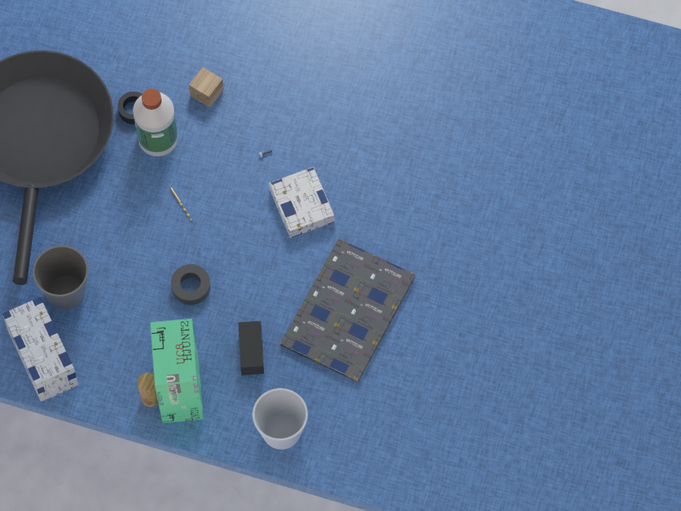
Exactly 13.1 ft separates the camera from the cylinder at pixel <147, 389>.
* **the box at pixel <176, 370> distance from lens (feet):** 12.8
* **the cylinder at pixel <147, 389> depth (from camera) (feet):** 13.1
